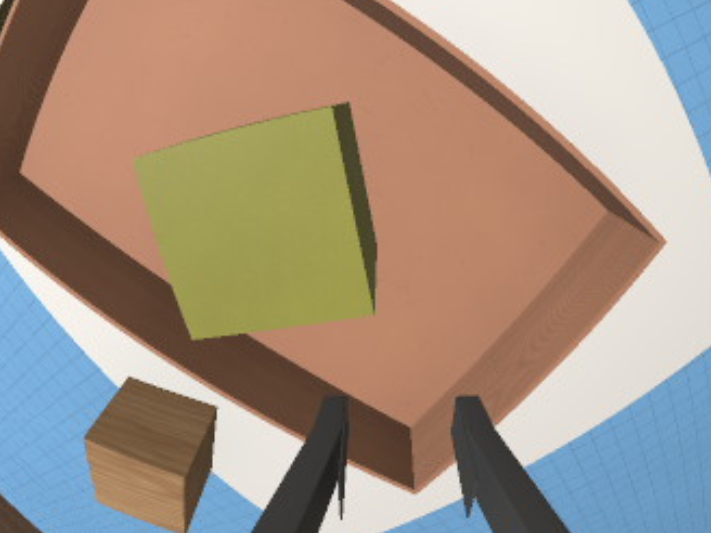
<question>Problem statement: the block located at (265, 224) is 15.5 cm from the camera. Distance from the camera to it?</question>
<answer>15.5 cm</answer>
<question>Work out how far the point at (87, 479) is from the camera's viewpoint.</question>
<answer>Roughly 34.7 cm</answer>
